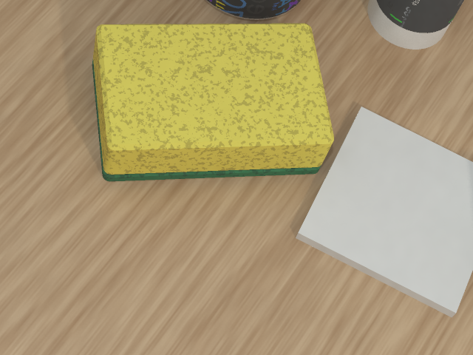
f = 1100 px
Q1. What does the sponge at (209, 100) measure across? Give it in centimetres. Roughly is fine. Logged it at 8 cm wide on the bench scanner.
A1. 8 cm

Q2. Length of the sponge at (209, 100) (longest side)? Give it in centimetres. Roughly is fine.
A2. roughly 12 cm

